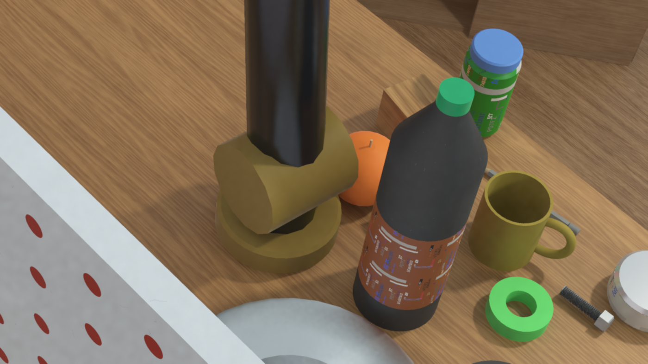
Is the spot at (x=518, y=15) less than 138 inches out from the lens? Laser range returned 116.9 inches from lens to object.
yes
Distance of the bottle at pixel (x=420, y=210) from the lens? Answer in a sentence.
That's 53.3 inches.
